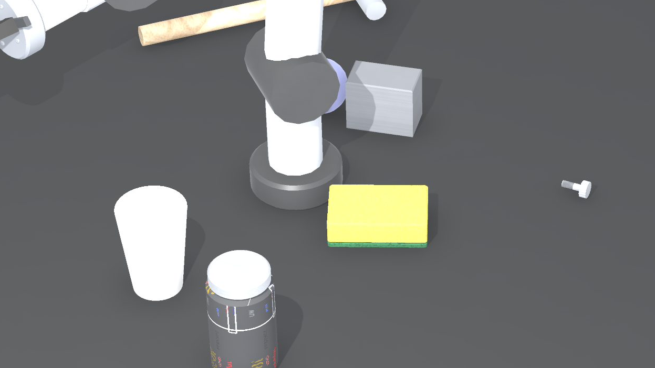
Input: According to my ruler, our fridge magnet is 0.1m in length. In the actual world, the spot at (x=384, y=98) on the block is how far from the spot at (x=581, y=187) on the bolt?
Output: 0.25m.
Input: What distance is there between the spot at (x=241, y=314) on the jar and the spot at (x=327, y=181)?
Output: 0.32m.
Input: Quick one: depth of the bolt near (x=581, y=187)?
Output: 2.58m.
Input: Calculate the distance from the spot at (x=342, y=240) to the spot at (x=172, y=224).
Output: 0.22m.
